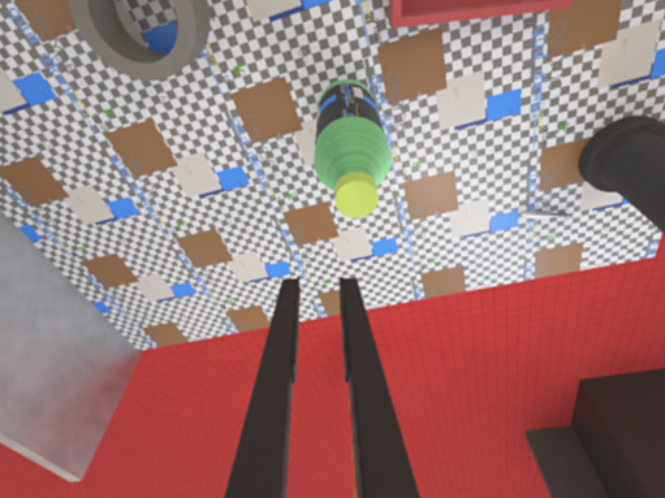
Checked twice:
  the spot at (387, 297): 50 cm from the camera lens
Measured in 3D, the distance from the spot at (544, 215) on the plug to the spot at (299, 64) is 31 cm.
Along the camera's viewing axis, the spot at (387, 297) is 50 cm out.
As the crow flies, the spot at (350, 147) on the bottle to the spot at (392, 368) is 159 cm.
